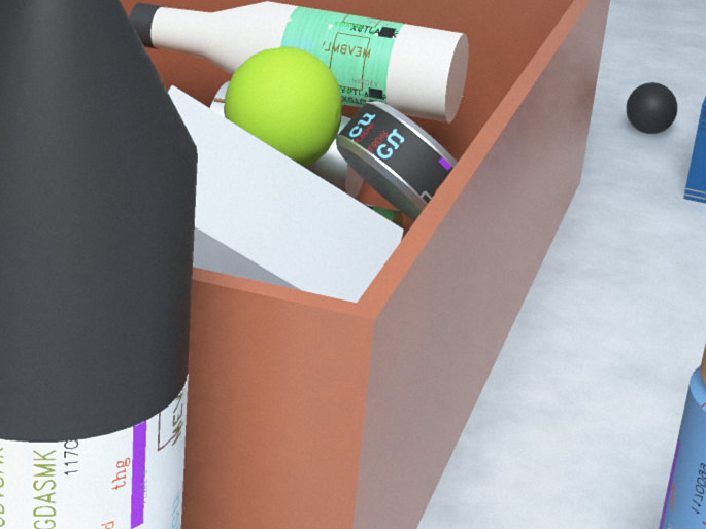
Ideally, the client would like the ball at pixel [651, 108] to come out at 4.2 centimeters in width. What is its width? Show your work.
Depth ≈ 119.6 cm
Endpoints: (626, 108), (677, 108)
Size in pixels = 677 - 626 = 51 px
Focal length ≈ 1450 px
Physical size = depth × size in pixels / focal length = 119.6 × 51 / 1450 = 4.2 cm
